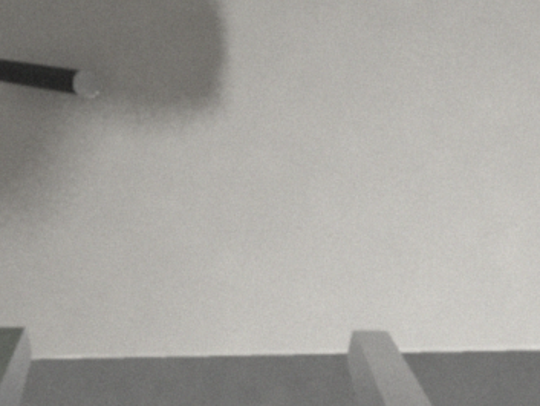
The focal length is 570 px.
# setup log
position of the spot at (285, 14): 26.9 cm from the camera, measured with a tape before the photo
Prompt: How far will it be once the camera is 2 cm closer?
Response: 24.9 cm

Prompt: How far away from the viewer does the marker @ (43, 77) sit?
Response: about 30.4 cm

